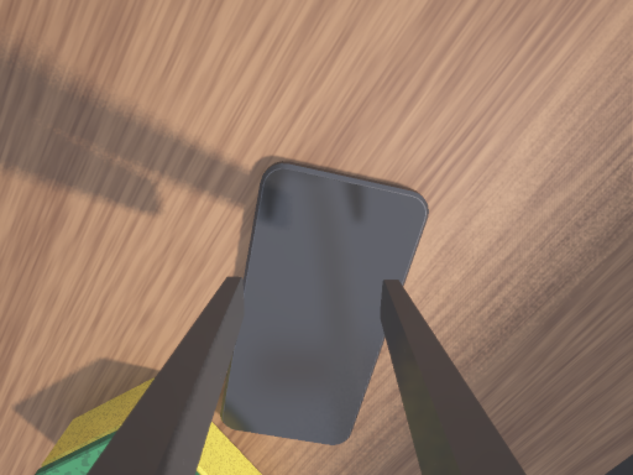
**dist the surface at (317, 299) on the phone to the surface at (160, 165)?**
Roughly 0.093 m

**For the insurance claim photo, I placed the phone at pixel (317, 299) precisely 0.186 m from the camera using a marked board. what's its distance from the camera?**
0.186 m

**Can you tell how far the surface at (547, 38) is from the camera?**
Roughly 0.151 m

